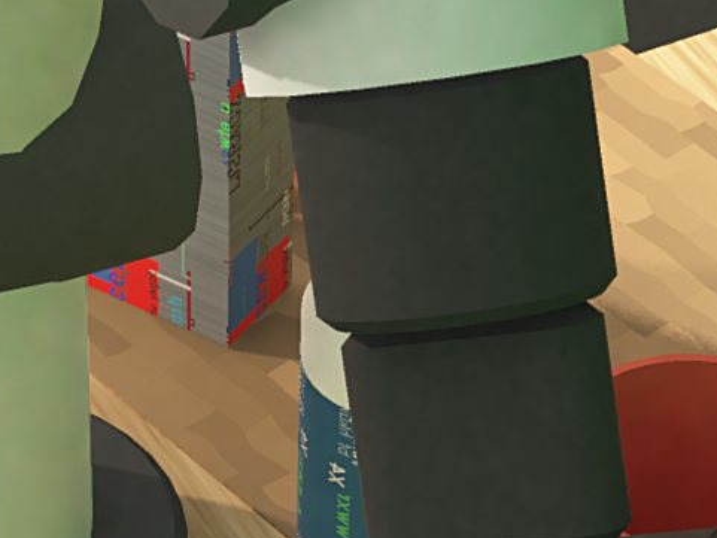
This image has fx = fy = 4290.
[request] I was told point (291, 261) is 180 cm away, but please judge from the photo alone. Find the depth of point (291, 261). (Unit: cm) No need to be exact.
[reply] ~141 cm.
